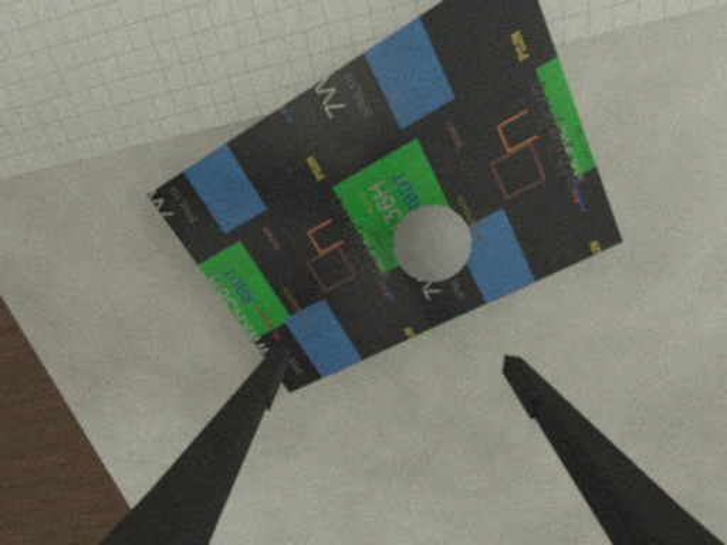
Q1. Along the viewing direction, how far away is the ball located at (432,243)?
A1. About 16.4 cm

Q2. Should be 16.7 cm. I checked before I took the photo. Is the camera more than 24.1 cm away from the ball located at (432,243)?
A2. No

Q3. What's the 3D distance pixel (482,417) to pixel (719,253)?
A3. About 18.7 cm

